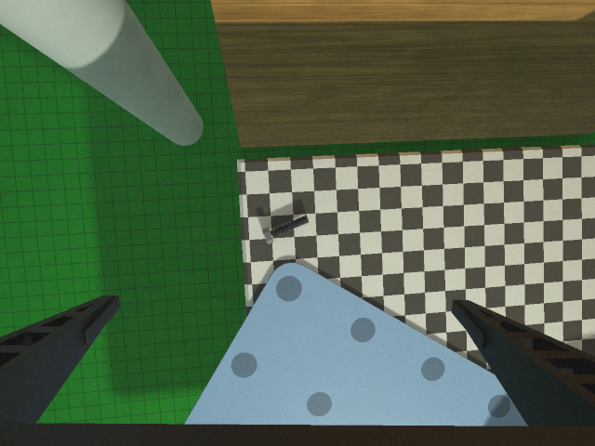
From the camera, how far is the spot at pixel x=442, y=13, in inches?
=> Along the camera's viewing axis, the spot at pixel x=442, y=13 is 10.9 inches out.
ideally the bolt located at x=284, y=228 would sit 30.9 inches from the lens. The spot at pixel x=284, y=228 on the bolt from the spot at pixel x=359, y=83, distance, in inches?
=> The segment joining the spot at pixel x=284, y=228 on the bolt and the spot at pixel x=359, y=83 has a length of 11 inches.
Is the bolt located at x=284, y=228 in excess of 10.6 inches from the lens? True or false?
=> False.
